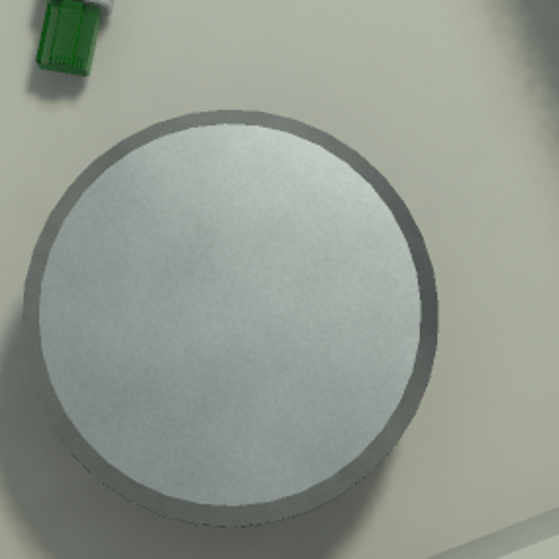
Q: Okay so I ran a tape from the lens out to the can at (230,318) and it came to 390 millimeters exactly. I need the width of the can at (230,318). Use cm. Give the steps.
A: Distance from the camera = 39.0 cm, as given
Opposite edges: (82, 465), (376, 171)
Apparent span = sqrt((376 - 82)^2 + (465 - 171)^2) = 416 px
Focal length: about 1700 px
Actual span = distance from the camera * apparent span / focal length = 39.0 * 416 / 1700 = 9.5 cm
